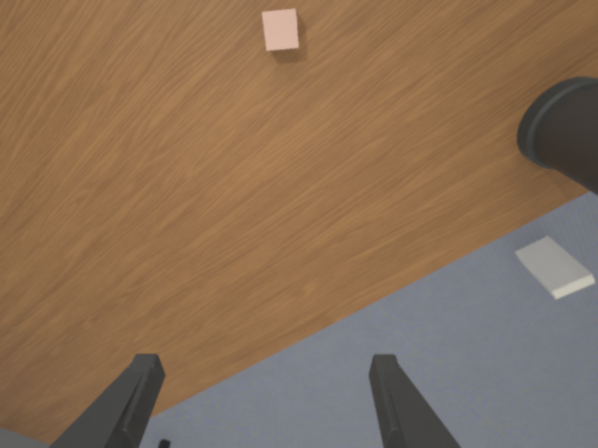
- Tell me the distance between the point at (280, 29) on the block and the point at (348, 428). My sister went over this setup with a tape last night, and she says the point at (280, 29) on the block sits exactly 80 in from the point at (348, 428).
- 80 in.
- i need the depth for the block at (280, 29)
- 7.3 in.
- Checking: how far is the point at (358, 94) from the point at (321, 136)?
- 1.6 in.
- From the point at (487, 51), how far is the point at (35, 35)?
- 11.8 in.
